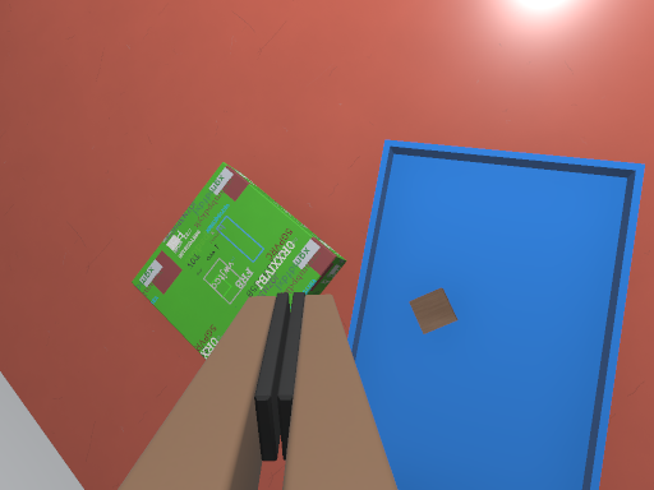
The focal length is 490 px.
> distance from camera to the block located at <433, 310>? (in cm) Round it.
38 cm
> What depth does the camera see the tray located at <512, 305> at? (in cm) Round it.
39 cm
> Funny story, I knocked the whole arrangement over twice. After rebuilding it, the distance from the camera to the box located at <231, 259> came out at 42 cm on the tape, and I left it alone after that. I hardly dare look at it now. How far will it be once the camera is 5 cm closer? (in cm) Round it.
37 cm
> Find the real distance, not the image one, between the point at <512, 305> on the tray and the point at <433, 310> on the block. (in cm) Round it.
7 cm
